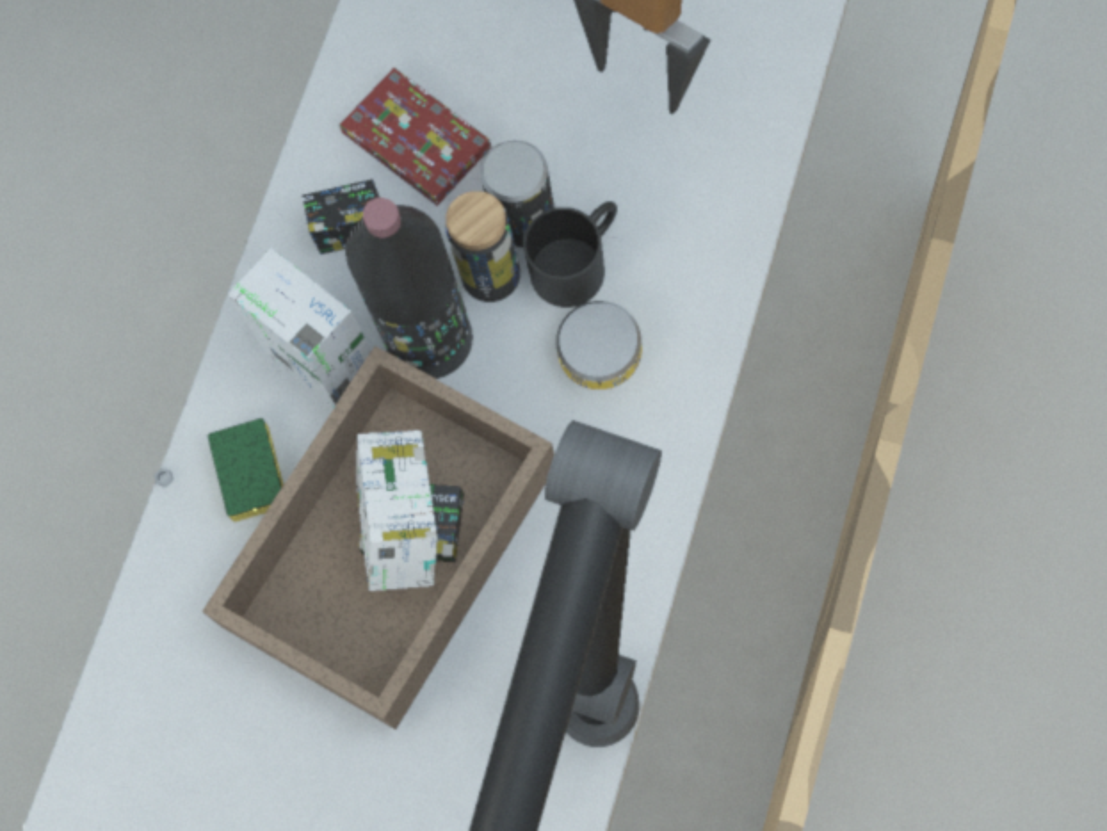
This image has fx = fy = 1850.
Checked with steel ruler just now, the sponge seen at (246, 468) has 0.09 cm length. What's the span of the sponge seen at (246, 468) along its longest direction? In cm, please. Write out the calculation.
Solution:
0.09 cm can't be right, so I'll go by the picture.
Depth ≈ 180.8 cm
Edge pixels: (236, 425), (259, 515)
Size in the image = √((259 - 236)² + (515 - 425)²) = 93 px
True size = depth × size in the image / focal length = 180.8 × 93 / 1850 = 9.1 cm
